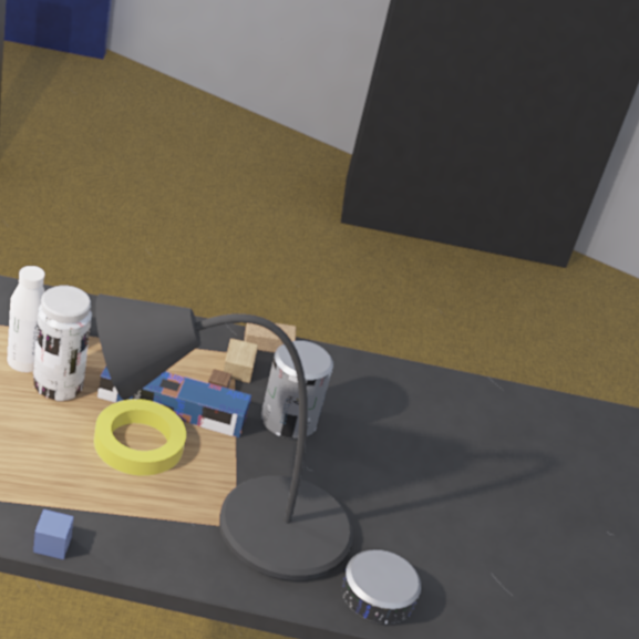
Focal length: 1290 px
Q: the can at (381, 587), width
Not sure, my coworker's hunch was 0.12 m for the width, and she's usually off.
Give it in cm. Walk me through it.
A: Distance from the camera: about 144.7 cm
Endpoints: (344, 574), (417, 599)
Apparent size = sqrt((417 - 344)^2 + (599 - 574)^2) = 77 px
Real size = distance from the camera * apparent size / focal length = 144.7 * 77 / 1290 = 8.6 cm
